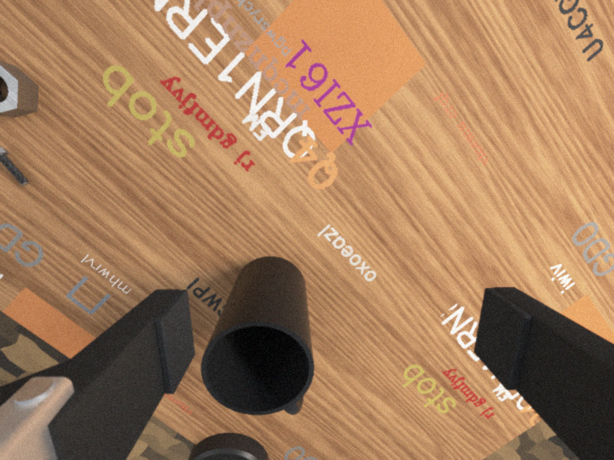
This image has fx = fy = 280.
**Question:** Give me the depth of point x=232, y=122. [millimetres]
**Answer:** 226 millimeters

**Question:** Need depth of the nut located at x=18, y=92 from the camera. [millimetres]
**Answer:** 198 millimeters

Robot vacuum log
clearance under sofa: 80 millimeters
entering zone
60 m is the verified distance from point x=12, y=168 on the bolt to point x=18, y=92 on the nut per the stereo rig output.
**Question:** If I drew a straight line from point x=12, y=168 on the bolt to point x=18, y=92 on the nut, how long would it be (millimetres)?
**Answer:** I think there's been a mix-up: it looks like 60 millimeters, not 60 m.

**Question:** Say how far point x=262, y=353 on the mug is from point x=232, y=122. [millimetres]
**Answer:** 185 millimeters

